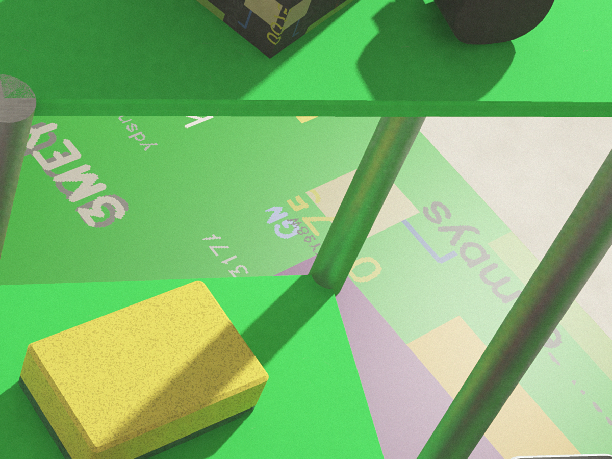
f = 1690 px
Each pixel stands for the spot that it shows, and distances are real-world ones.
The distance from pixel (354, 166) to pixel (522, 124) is 1301 mm.
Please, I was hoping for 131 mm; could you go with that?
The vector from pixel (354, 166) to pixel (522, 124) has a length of 1301 mm.
